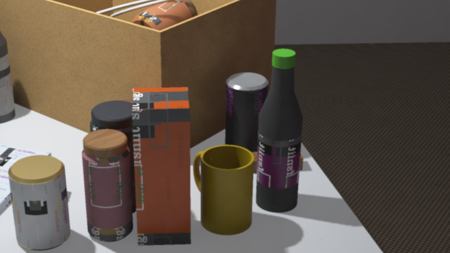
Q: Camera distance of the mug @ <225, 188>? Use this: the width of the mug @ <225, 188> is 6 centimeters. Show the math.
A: Real span ≈ 6.0 cm (given)
Edges: (199, 190), (252, 190)
Apparent span = 252 − 199 = 53 px
Focal length ≈ 820 px
Depth = focal length × real span / apparent span = 820 × 6.0 / 53 = 92.8 cm
